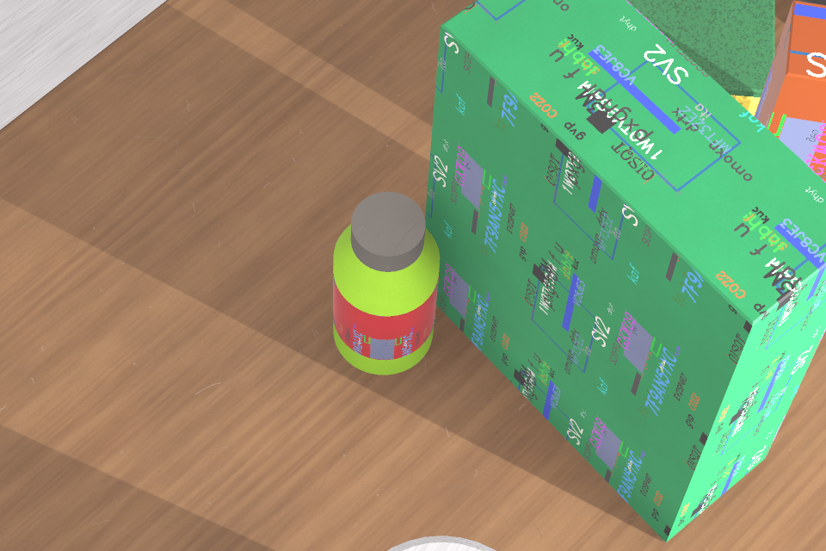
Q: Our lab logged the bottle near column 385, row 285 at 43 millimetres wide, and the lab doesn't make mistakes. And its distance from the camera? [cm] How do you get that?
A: Physical size: about 4.3 cm, as given
Edge pixels: (333, 283), (437, 283)
Size in the image = 437 - 333 = 104 px
Focal length: about 2020 px
Depth = focal length * physical size / size in the image = 2020 * 4.3 / 104 = 83.5 cm
